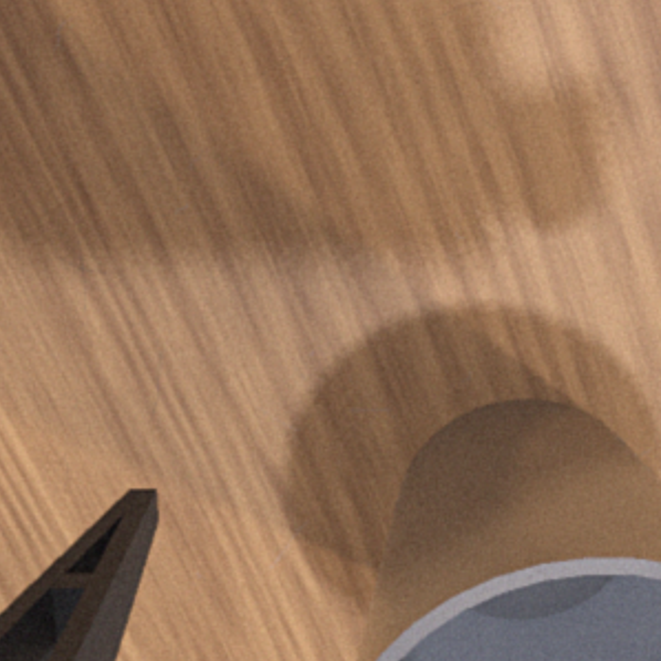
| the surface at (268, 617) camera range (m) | 0.273 |
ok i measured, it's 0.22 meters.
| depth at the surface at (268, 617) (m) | 0.22 |
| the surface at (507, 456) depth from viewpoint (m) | 0.172 |
